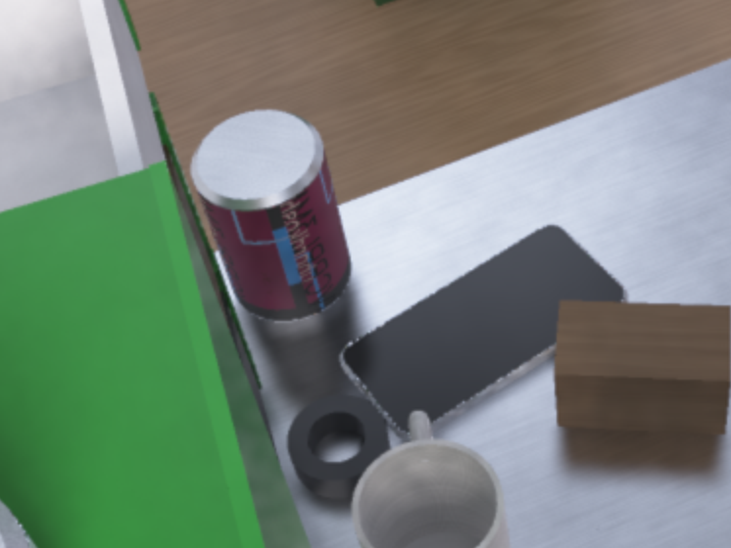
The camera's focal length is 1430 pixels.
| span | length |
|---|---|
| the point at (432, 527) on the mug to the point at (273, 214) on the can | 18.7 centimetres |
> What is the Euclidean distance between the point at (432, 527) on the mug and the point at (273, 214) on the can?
18.7 centimetres
